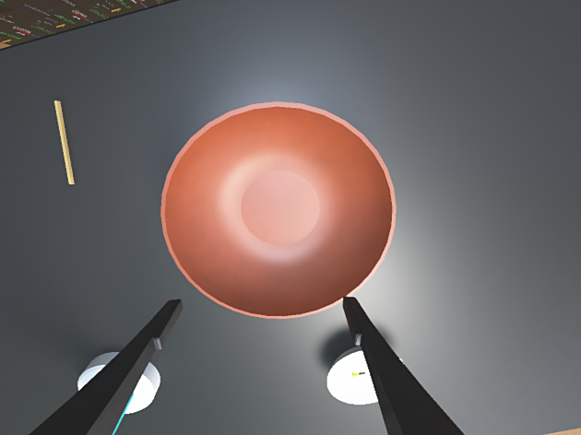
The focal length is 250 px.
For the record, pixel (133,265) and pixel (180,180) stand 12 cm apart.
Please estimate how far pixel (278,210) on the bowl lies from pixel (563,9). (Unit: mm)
approx. 249 mm
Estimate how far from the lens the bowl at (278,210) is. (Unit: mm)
approx. 216 mm
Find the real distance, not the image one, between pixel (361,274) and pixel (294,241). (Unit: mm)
approx. 65 mm
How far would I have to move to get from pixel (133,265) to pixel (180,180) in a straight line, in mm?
120 mm
